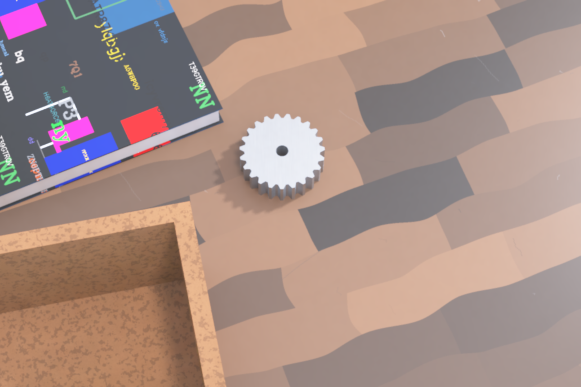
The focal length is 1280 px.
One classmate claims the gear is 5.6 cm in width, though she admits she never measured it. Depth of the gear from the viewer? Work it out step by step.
Actual size ≈ 4.5 cm
Edge pixels: (240, 157), (323, 157)
Apparent size = 323 - 240 = 83 px
Depth = focal length · actual size / apparent size = 1280 · 4.5 / 83 = 69.4 cm
